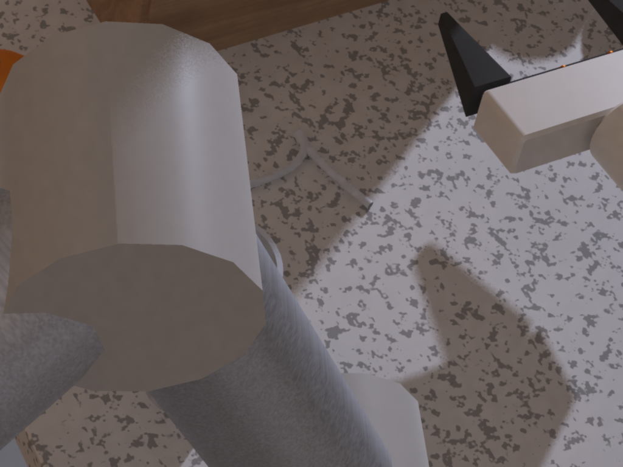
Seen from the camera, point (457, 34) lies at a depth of 1.05 metres.
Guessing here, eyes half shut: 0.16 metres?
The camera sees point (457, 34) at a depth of 1.05 metres.
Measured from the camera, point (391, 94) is 1.15 metres away.
